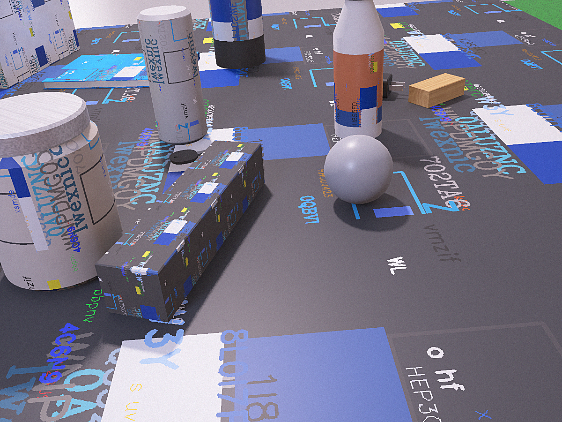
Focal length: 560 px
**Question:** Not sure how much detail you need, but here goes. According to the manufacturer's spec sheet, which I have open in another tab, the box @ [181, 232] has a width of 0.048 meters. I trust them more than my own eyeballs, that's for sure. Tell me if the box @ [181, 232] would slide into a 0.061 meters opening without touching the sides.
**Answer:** Yes

